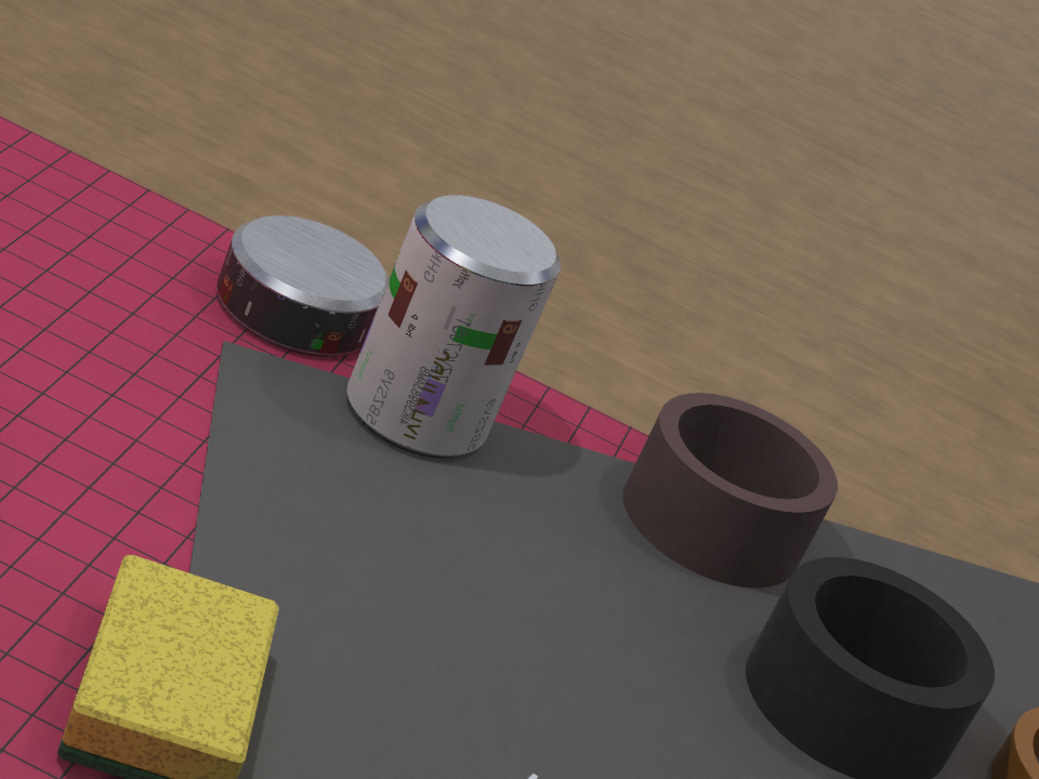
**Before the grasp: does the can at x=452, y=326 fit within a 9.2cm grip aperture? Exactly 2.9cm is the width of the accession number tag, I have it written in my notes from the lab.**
yes

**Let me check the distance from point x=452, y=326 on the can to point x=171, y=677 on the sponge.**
about 26.4cm

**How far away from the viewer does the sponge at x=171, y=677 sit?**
about 85.6cm

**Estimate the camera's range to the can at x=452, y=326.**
about 105.8cm

